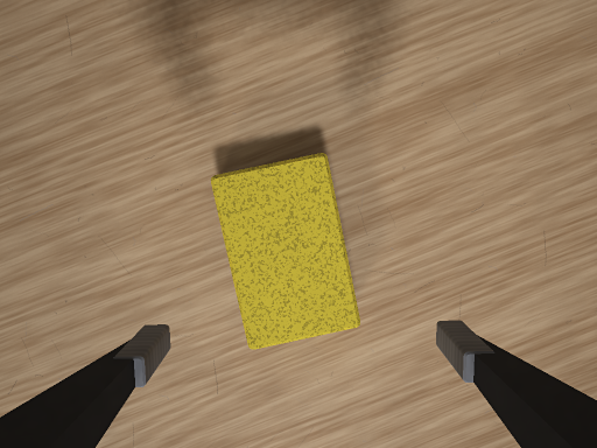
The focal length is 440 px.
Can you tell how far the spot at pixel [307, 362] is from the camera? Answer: 28.4 cm.
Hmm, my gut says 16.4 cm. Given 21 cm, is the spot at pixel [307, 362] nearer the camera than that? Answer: No.
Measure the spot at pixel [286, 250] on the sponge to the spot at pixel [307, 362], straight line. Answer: 8.4 cm.
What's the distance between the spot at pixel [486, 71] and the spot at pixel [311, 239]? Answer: 15.2 cm.
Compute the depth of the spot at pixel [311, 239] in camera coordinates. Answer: 24.7 cm.
